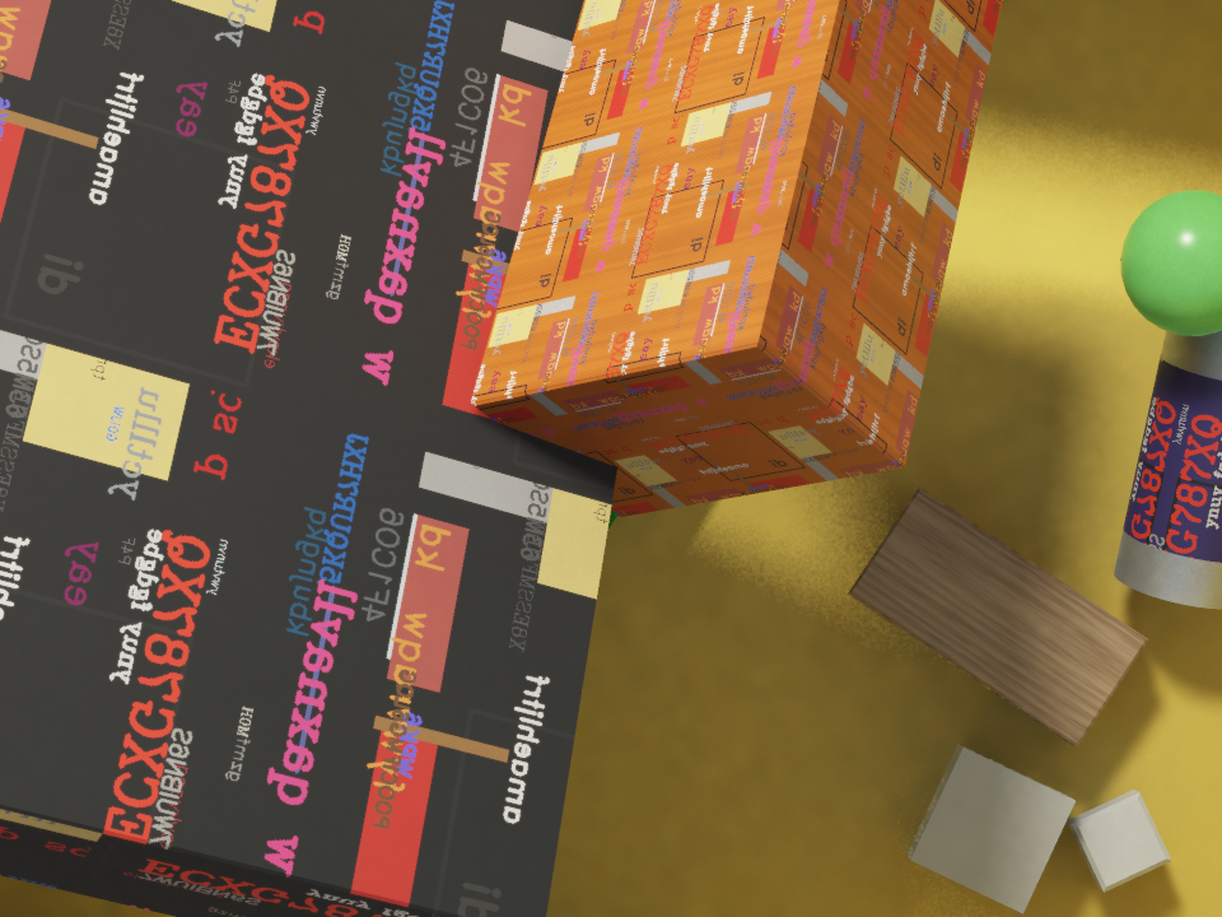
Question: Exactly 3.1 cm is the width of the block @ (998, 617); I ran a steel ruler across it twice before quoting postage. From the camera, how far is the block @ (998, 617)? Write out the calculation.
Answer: Physical size = 3.1 cm, as given
Endpoints: (962, 670), (1033, 563)
Size in pixels = √((1033 − 962)² + (670 − 563)²) = 128 px
Focal length ≈ 3290 px
Depth = focal length × physical size ÷ size in pixels = 3290 × 3.1 ÷ 128 = 79.7 cm
